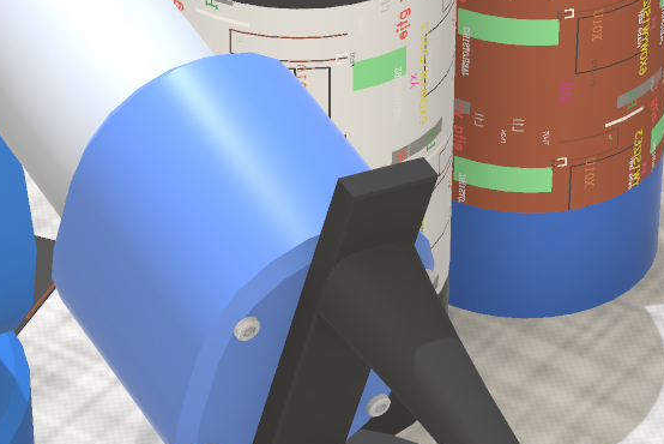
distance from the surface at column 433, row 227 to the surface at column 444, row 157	21 millimetres.
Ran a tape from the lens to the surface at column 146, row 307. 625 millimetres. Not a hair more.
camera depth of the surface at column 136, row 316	629 millimetres.
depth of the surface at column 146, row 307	625 millimetres.
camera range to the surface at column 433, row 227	971 millimetres.
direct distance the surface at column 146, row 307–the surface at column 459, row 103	390 millimetres.
